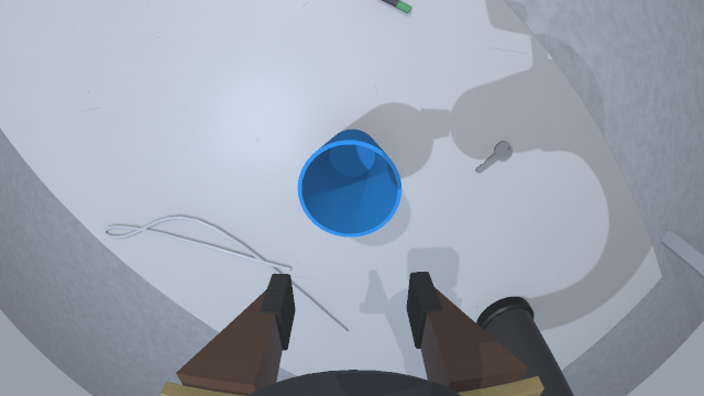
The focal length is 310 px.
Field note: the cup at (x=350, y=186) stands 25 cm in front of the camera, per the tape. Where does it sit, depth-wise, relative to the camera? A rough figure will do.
25 cm
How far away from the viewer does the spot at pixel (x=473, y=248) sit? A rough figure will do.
29 cm
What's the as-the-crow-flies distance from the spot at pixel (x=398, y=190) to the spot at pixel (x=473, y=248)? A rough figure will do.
16 cm
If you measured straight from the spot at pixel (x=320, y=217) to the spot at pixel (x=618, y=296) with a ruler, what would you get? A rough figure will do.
45 cm
